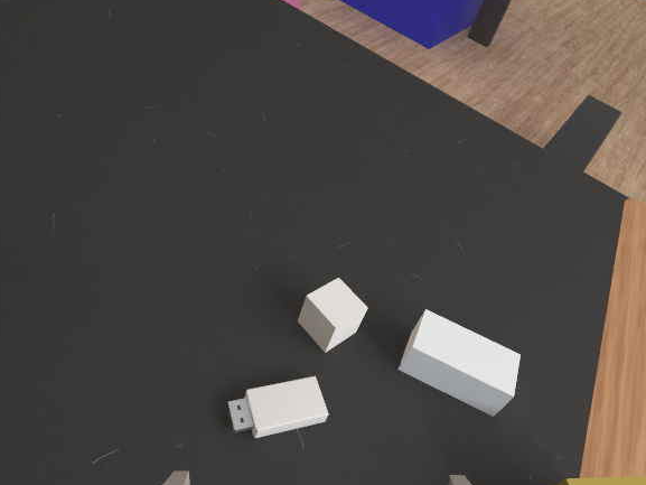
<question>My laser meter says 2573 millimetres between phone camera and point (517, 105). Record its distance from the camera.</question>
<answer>2573 millimetres</answer>
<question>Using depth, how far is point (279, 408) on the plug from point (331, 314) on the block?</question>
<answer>61 millimetres</answer>
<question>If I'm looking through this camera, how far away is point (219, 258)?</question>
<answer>359 millimetres</answer>
